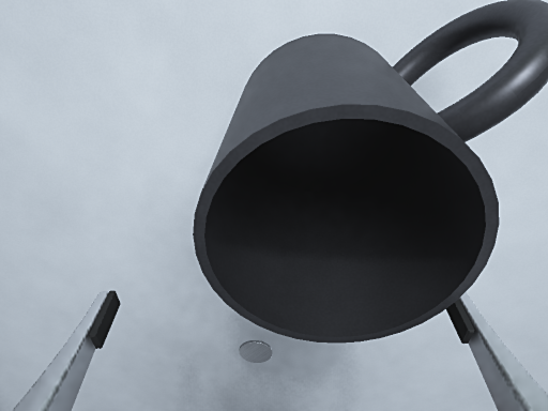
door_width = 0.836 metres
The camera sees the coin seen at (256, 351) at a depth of 0.266 metres.
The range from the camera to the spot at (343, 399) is 0.299 metres.
